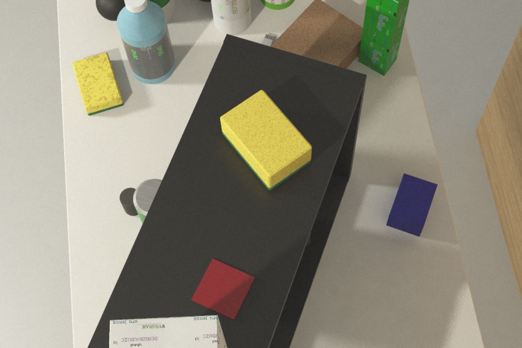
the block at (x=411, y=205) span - 3 inches
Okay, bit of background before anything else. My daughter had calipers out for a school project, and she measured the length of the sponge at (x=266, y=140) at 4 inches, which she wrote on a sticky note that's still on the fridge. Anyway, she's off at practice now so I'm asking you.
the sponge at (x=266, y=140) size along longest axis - 4 inches
